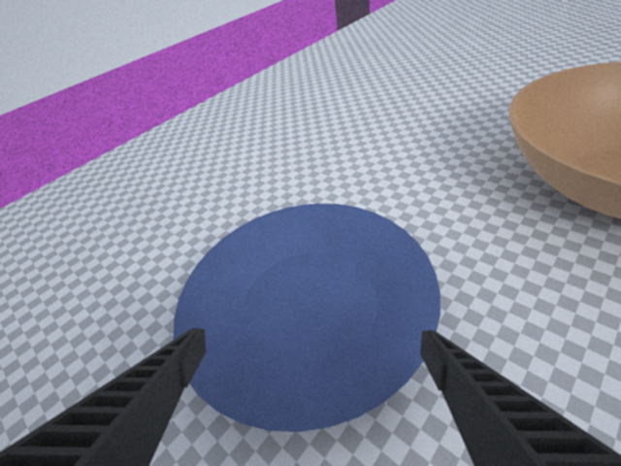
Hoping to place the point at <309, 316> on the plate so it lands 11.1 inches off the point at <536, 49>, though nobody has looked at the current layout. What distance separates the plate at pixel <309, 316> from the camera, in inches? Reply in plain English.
8.1 inches or so.

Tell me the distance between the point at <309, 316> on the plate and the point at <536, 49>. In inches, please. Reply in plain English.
Estimated: 18.4 inches.

